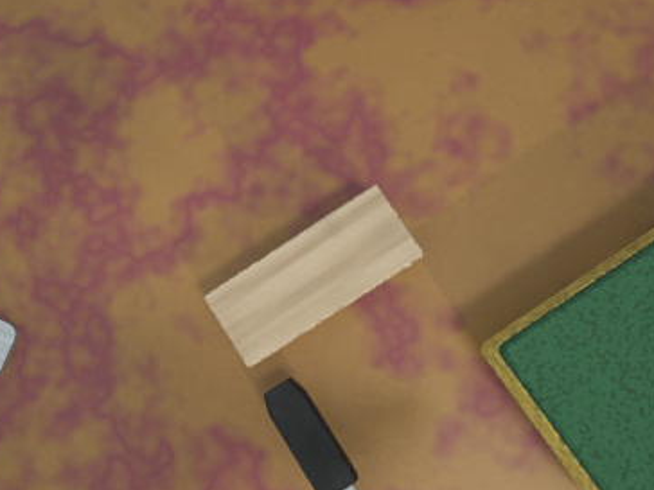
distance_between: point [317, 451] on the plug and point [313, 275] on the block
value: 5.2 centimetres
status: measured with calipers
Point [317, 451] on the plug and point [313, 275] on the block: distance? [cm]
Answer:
5.2 centimetres
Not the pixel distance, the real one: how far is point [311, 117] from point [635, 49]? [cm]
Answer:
approx. 10.2 centimetres
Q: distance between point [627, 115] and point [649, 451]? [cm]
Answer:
approx. 10.1 centimetres
